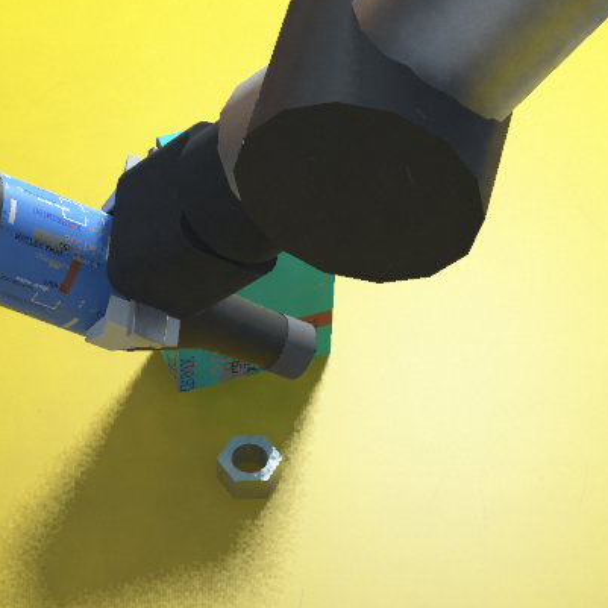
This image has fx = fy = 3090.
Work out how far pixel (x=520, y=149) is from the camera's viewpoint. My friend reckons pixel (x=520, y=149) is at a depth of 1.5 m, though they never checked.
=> That's 1.94 m.
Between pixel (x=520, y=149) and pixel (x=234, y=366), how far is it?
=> Close to 0.26 m.
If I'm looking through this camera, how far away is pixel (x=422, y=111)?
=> Depth: 1.26 m.
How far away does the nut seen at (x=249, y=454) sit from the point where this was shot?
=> 1.76 m, roughly.
